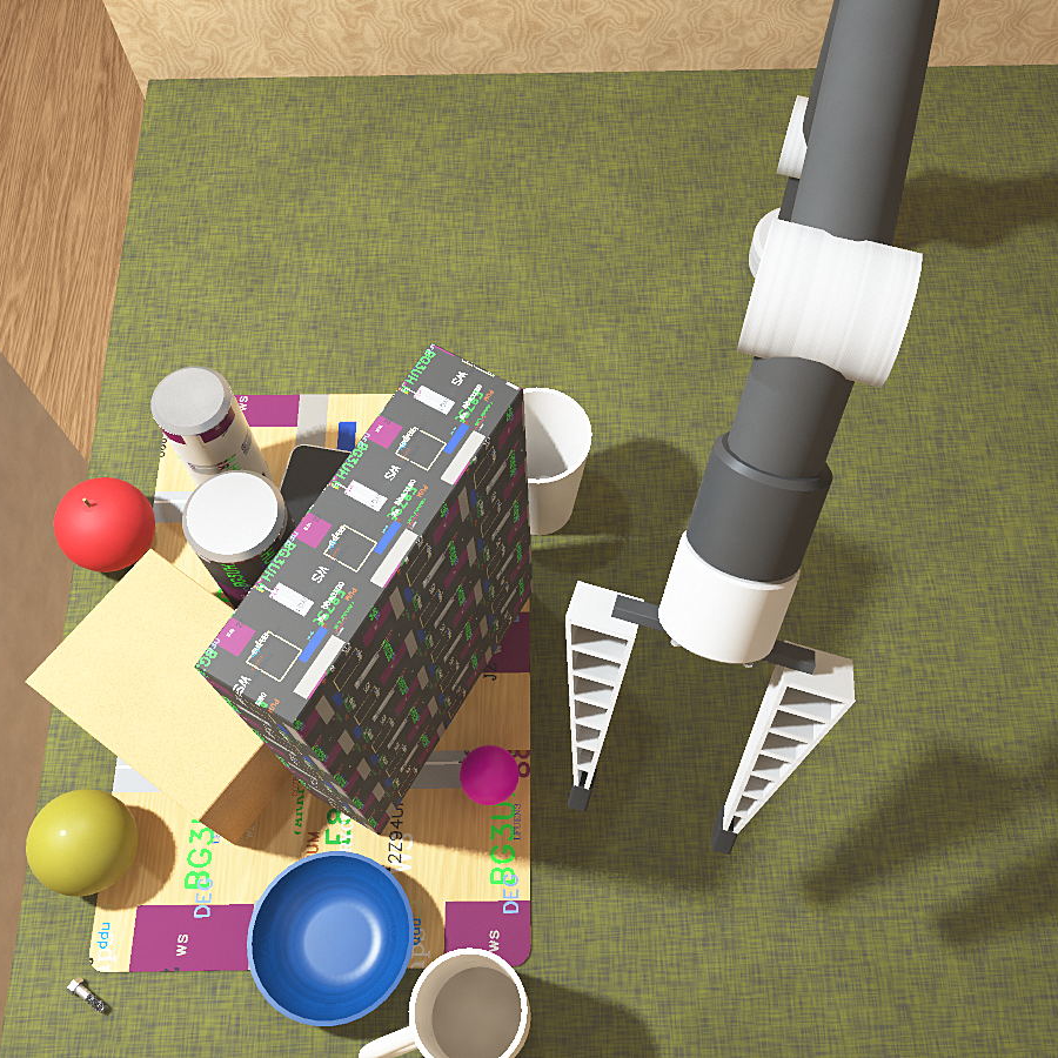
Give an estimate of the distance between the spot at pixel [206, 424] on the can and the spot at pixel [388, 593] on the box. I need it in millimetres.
274 mm.
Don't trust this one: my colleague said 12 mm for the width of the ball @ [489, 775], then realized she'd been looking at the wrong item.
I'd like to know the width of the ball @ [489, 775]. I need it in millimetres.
38 mm.
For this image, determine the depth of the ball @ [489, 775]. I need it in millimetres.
770 mm.
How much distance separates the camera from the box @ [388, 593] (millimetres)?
563 mm.
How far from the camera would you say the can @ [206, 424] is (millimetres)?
770 mm.
